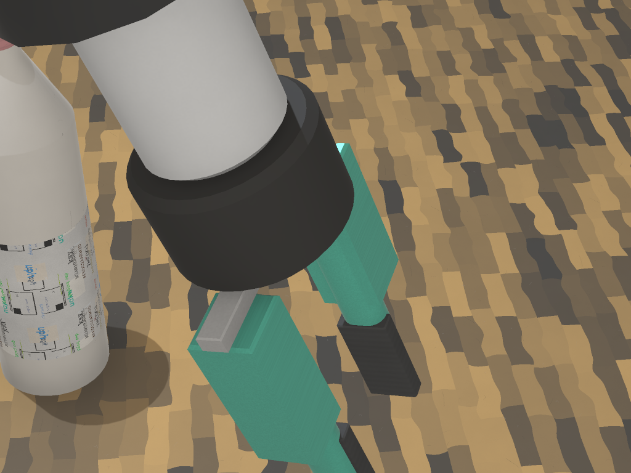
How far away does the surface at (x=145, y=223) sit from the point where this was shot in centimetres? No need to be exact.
107 cm

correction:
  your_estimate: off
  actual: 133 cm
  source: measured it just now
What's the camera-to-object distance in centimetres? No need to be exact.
133 cm

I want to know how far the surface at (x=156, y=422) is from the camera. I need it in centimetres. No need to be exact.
109 cm

